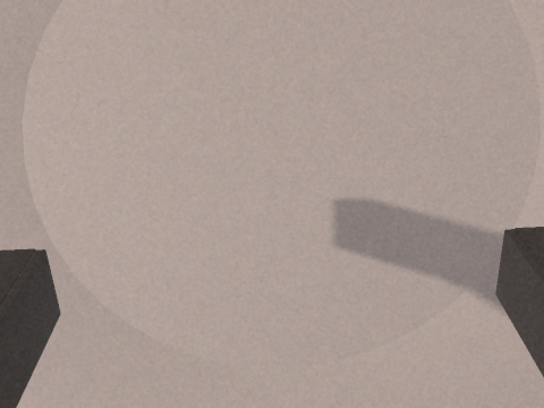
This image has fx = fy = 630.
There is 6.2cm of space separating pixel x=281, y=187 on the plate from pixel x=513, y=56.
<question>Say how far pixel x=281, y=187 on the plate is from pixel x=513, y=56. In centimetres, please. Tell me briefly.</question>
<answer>6.2cm</answer>
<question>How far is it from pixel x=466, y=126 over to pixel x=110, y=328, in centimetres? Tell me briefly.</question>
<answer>10.6cm</answer>
